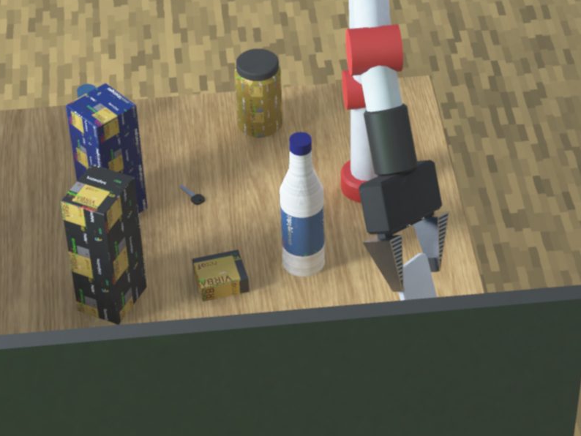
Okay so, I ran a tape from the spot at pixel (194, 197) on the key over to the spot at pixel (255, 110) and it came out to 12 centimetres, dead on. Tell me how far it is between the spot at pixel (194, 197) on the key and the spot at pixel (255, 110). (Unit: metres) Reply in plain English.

The direct distance between the spot at pixel (194, 197) on the key and the spot at pixel (255, 110) works out to 0.12 metres.

